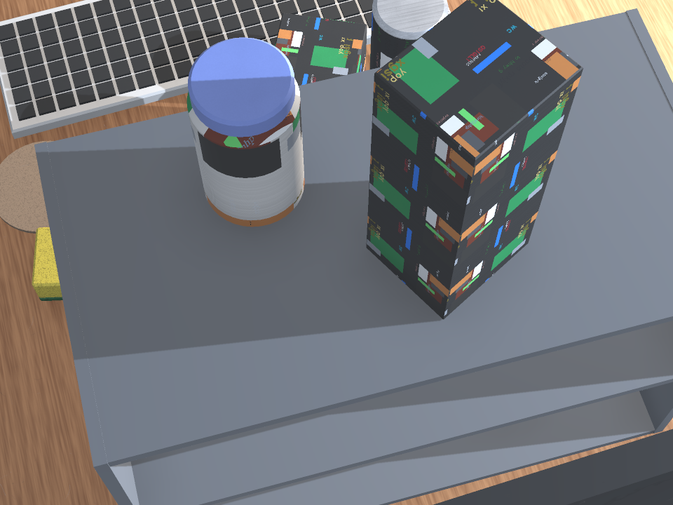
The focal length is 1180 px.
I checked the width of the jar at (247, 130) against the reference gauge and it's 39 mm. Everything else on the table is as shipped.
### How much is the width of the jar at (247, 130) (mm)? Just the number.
39

